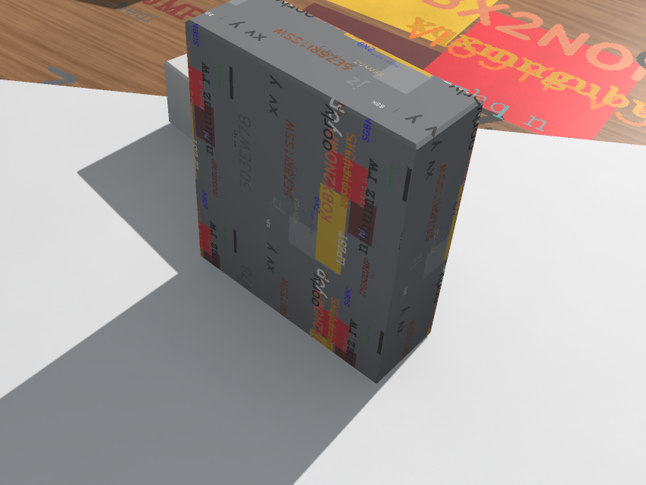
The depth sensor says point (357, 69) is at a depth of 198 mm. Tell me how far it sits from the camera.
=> 198 mm
